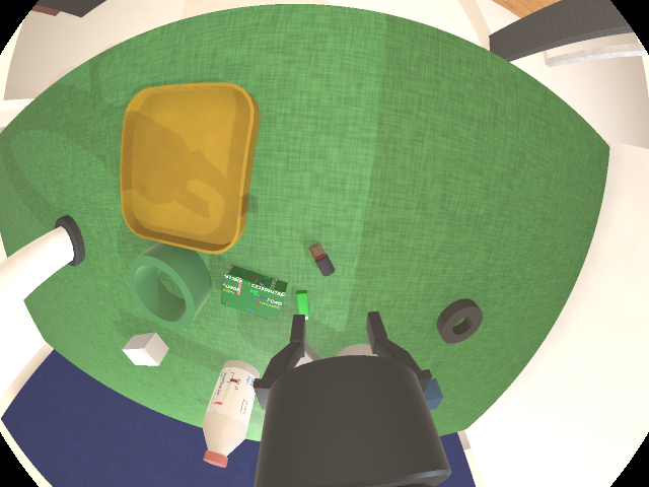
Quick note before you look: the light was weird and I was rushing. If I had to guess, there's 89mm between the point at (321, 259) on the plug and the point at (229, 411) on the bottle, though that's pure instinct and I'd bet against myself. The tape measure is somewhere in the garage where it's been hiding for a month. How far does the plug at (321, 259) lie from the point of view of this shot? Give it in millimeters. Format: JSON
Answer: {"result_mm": 233}
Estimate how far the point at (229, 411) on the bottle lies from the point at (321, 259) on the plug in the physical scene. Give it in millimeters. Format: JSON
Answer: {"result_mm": 235}
